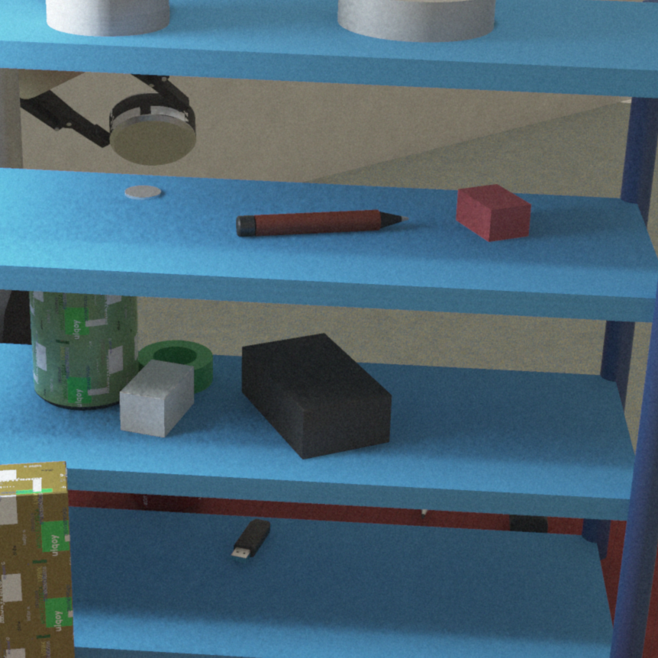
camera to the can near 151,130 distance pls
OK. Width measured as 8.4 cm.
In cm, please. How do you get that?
Physical size ≈ 8.4 cm (given)
Edge pixels: (109, 128), (195, 128)
Apparent size = 195 - 109 = 86 px
Focal length ≈ 1540 px
Distance = focal length · physical size / apparent size = 1540 · 8.4 / 86 = 150.4 cm
